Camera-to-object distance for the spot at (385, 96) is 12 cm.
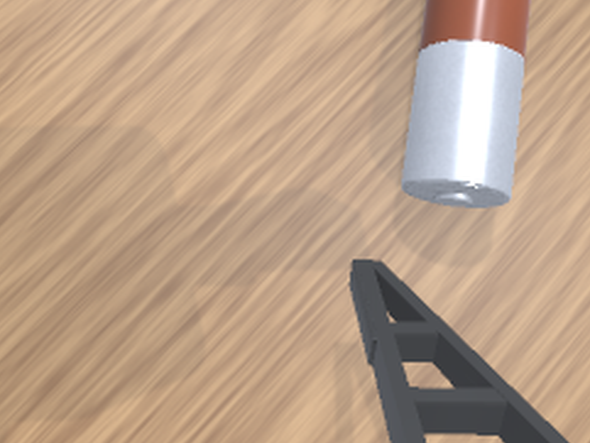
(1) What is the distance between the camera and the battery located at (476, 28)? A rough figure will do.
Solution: 11 cm.
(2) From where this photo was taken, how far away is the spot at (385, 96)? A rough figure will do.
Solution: 12 cm.
